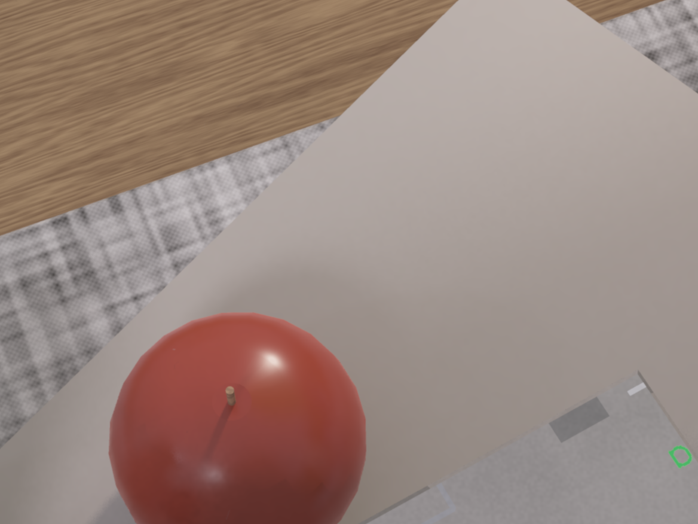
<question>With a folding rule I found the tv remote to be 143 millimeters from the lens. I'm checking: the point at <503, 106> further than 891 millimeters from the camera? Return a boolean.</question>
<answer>False</answer>
